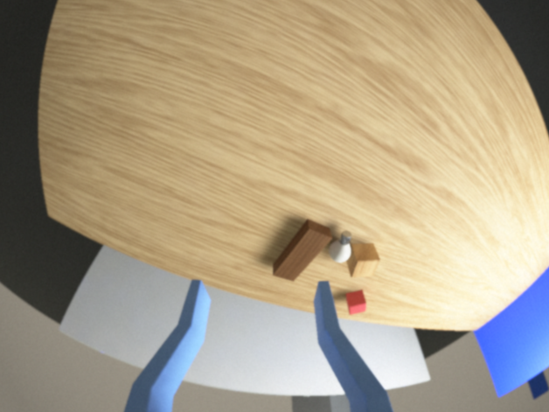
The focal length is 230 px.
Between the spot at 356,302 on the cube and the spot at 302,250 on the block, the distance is 17 centimeters.
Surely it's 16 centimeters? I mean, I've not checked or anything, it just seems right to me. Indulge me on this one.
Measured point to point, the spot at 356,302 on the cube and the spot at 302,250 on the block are 17 centimeters apart.
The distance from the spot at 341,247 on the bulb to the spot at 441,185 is 16 centimeters.
